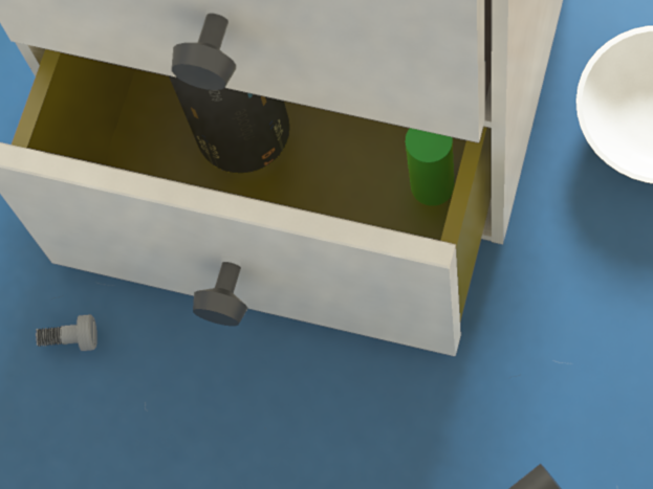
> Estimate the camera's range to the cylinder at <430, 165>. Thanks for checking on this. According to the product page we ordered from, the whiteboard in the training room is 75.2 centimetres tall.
90.5 centimetres.
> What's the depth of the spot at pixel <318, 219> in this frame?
80.4 centimetres.
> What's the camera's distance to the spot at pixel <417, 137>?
90.5 centimetres.
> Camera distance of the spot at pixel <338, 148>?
97.9 centimetres.
